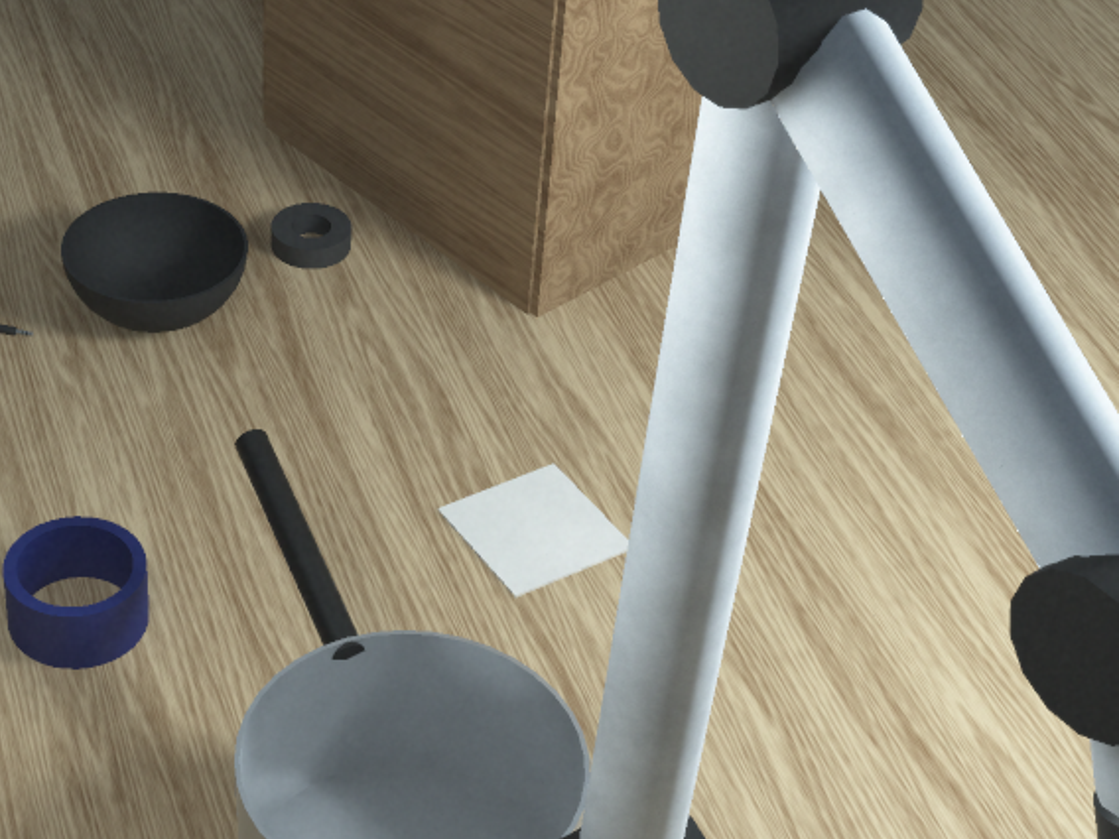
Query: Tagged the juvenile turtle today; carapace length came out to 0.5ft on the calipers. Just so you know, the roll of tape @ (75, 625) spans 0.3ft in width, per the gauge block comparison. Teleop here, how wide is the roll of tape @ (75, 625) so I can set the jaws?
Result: Using the given value, 0.3ft.
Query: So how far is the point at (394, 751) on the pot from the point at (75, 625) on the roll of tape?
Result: I get 0.7ft.
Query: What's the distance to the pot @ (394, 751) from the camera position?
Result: 4.8ft.
